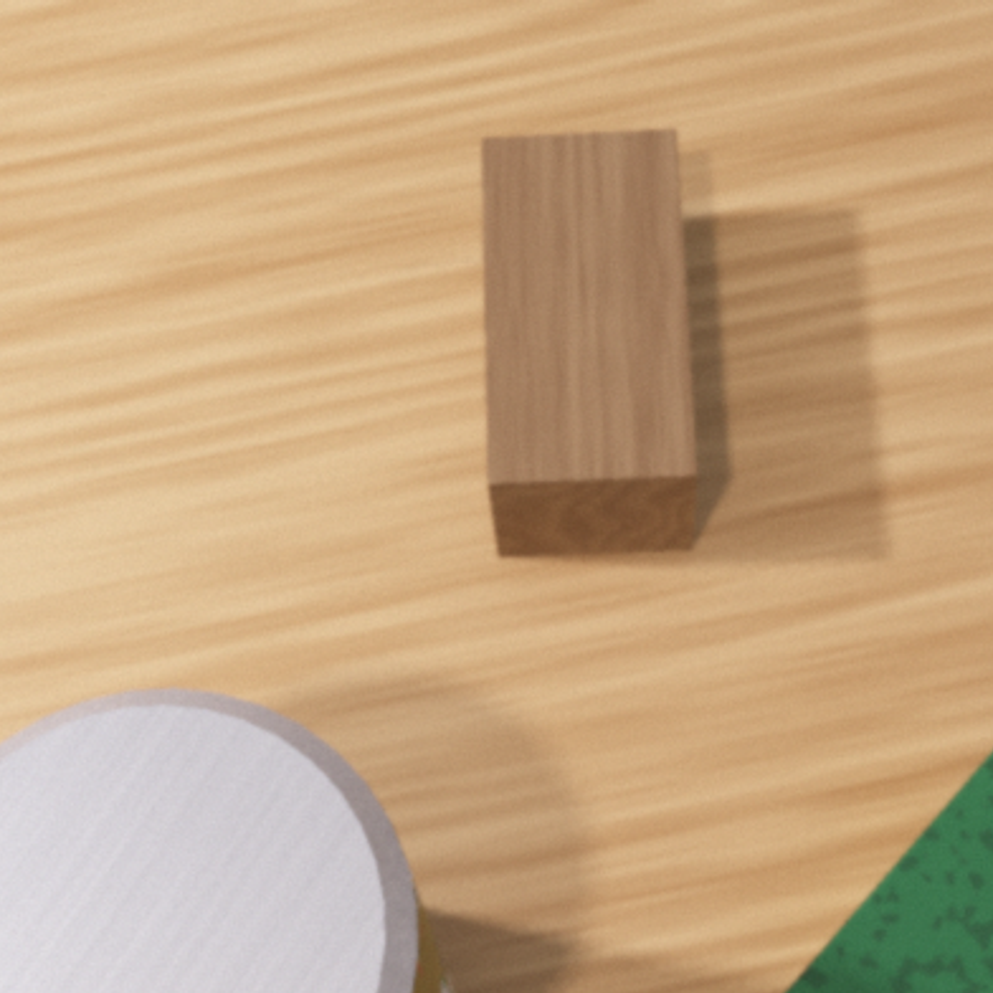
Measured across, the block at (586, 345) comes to 1.5 inches.
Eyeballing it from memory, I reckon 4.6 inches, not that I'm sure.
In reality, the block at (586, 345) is 1.5 inches wide.
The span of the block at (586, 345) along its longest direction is 3.2 inches.
